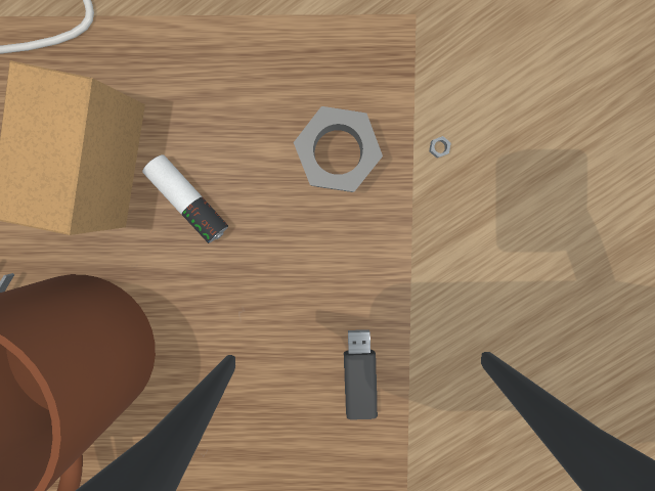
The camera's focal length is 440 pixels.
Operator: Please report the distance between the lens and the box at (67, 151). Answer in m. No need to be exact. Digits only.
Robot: 0.19
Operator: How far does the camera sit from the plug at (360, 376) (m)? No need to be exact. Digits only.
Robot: 0.24
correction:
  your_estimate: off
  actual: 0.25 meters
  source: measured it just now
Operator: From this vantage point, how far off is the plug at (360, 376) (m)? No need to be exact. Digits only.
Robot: 0.25
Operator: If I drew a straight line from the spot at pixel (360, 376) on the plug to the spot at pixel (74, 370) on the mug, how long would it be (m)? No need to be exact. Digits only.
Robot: 0.14
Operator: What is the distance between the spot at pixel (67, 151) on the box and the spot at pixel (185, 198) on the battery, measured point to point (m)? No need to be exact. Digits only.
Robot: 0.06
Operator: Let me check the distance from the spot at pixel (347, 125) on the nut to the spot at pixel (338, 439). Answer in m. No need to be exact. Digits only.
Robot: 0.18
